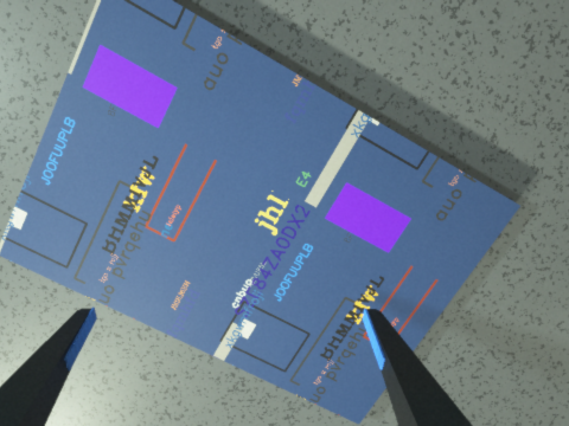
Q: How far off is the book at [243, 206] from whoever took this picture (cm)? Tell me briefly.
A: The depth of the book at [243, 206] is 21.2 centimetres.
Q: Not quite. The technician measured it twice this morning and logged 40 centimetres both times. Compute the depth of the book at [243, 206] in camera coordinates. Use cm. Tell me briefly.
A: Measured from the camera, the book at [243, 206] is 40 centimetres away.
